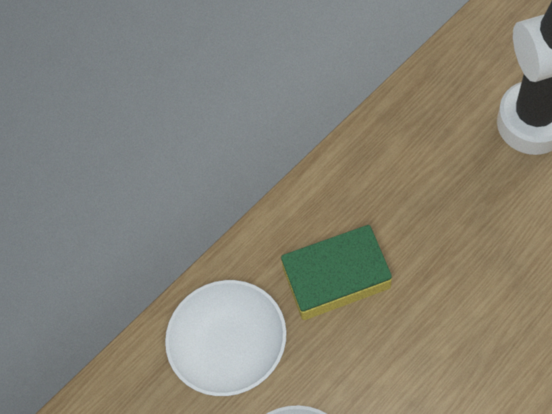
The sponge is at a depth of 992 millimetres.
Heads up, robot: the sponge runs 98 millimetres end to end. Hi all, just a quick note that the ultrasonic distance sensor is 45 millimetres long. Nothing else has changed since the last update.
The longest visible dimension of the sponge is 98 millimetres.
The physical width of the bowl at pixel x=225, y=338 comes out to 115 millimetres.
